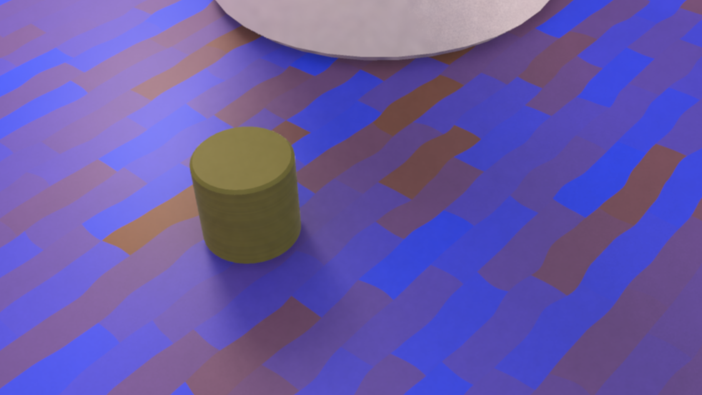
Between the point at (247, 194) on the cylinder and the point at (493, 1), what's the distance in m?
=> approximately 0.129 m
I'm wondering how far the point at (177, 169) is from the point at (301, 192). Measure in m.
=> approximately 0.041 m
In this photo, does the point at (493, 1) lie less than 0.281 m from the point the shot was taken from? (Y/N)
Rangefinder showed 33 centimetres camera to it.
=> N
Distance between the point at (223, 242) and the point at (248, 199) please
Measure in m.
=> approximately 0.02 m
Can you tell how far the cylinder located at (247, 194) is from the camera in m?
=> approximately 0.242 m
